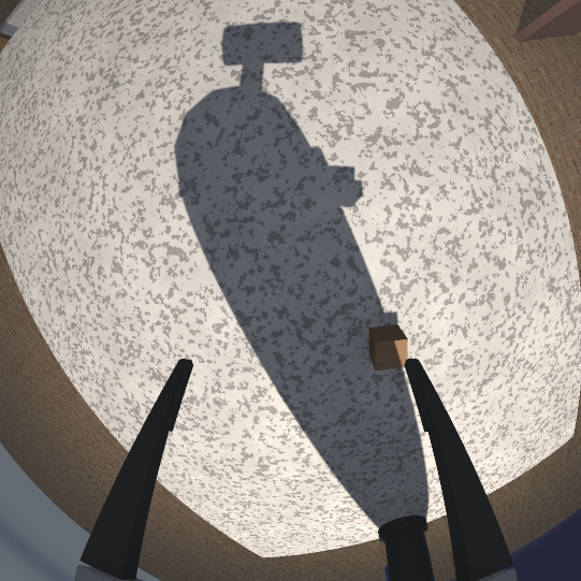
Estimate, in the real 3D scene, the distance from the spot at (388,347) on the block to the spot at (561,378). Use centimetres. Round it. 31 centimetres.
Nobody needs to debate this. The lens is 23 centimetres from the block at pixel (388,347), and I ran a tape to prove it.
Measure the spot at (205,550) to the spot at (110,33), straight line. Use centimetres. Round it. 313 centimetres.
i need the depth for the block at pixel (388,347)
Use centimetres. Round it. 23 centimetres.
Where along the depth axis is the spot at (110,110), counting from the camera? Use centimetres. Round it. 22 centimetres.
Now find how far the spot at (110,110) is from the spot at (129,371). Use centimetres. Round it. 31 centimetres.
